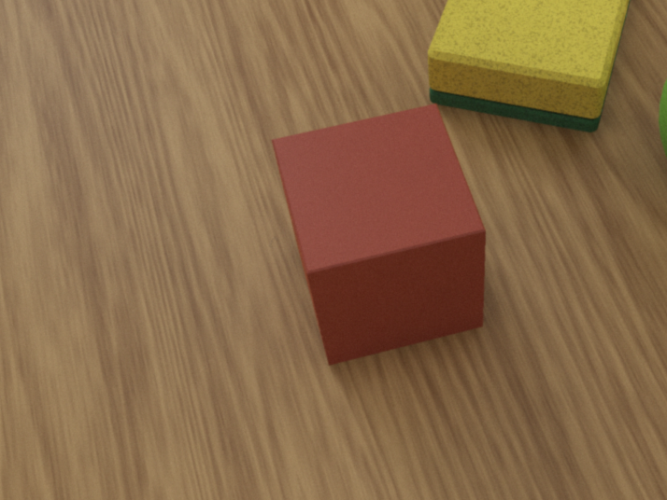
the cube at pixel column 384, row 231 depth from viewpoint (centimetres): 26.8
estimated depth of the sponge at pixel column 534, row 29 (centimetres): 34.4
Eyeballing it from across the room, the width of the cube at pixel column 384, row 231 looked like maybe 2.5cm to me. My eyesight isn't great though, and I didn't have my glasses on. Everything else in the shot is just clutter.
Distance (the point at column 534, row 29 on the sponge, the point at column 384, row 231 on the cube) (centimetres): 12.1
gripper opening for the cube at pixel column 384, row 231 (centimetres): 5
